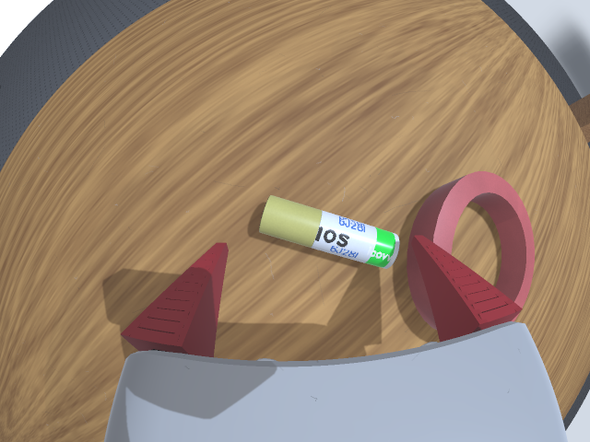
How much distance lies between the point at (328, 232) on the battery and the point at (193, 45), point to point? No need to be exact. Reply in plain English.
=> Measured in 3D, the distance from the point at (328, 232) on the battery to the point at (193, 45) is 0.16 m.
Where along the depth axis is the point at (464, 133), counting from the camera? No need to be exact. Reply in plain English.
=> The point at (464, 133) is at a depth of 0.14 m.
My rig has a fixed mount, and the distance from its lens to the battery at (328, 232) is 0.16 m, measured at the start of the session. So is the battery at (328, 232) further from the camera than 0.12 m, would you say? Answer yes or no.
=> yes
